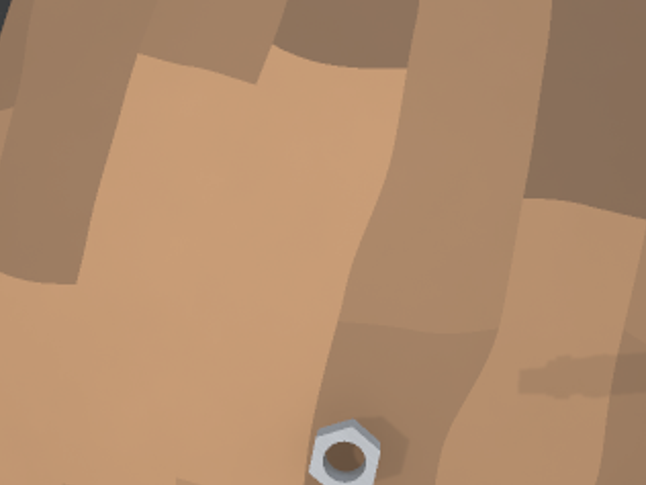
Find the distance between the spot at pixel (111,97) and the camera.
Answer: Approx. 25.7 cm
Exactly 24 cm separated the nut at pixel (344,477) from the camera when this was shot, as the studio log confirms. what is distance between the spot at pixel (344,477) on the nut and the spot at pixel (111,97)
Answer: Approx. 19.3 cm
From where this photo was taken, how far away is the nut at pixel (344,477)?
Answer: 24 cm
